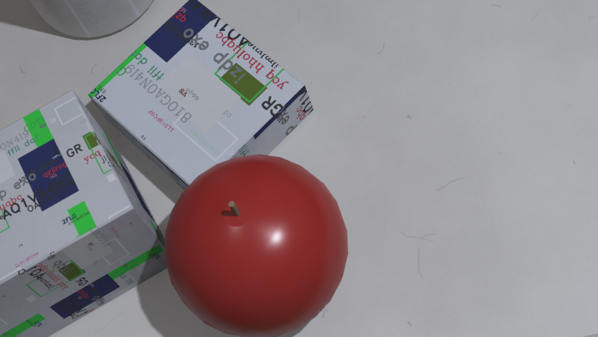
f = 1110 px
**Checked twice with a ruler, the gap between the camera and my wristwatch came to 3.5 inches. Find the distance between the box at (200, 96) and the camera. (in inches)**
21.2 inches

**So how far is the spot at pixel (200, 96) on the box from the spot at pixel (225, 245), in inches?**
4.3 inches

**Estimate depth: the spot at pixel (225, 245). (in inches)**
17.8 inches

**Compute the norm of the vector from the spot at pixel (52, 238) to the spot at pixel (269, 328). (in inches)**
3.9 inches

